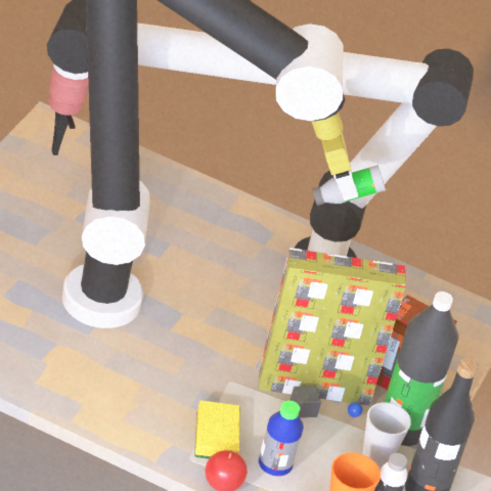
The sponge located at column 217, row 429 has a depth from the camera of 12.4 ft.
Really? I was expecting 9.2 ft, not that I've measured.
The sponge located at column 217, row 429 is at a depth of 12.4 ft.
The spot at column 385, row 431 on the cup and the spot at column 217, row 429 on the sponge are 1 ft apart.
